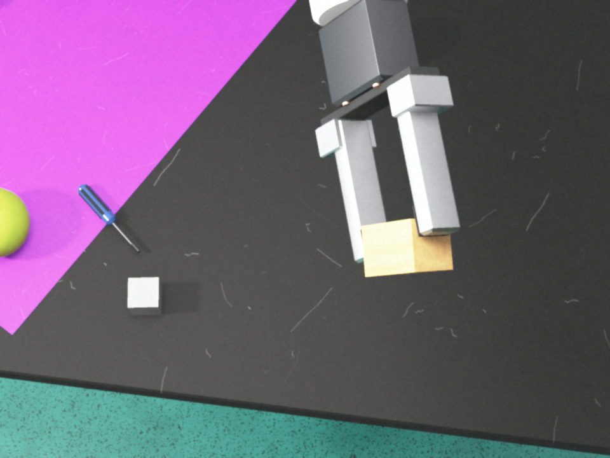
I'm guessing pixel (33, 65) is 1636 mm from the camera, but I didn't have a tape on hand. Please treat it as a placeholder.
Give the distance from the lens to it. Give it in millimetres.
about 1251 mm
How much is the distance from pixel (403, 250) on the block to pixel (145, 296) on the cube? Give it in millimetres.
about 418 mm
